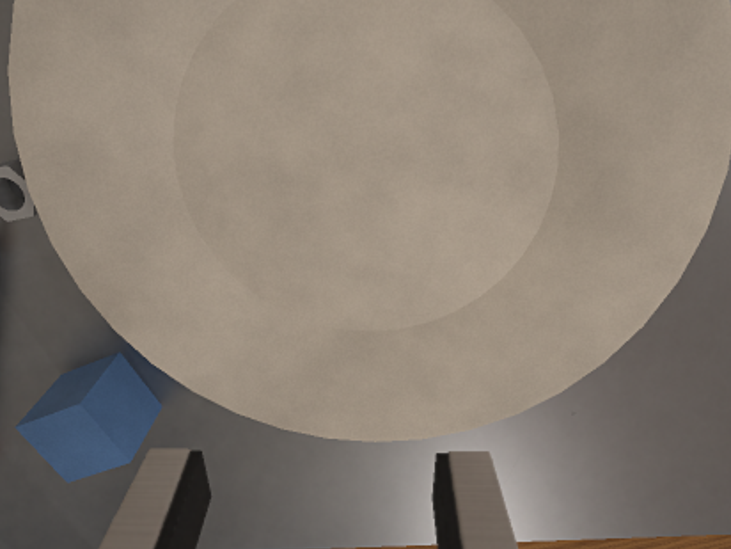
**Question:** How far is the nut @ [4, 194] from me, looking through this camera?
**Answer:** 20 cm

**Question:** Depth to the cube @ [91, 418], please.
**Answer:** 21.1 cm

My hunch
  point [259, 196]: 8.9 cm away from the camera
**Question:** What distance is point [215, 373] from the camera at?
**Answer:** 22.2 cm

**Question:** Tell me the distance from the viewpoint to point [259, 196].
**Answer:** 19.4 cm

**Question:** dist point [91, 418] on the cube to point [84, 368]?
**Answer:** 3.5 cm

